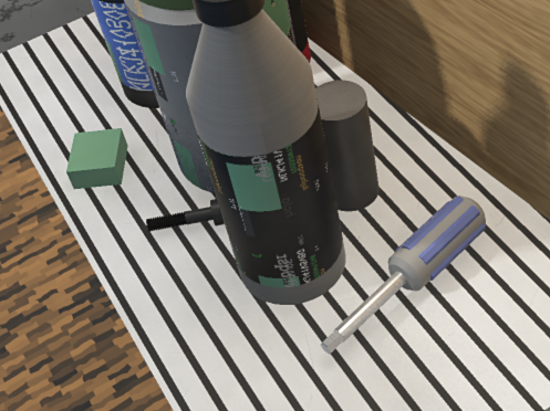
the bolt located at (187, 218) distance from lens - 59.3 cm
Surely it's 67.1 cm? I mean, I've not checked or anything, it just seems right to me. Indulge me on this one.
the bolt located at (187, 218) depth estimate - 59.3 cm
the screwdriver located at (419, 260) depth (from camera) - 52.9 cm
